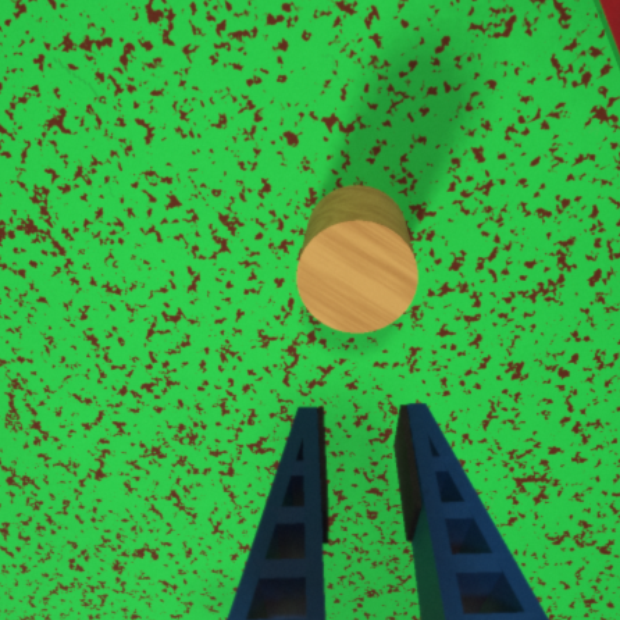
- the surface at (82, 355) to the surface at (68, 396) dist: 19 millimetres
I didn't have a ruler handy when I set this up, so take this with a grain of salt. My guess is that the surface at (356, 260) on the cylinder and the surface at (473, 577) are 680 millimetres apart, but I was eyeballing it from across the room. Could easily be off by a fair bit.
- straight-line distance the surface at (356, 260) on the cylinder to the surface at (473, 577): 83 millimetres
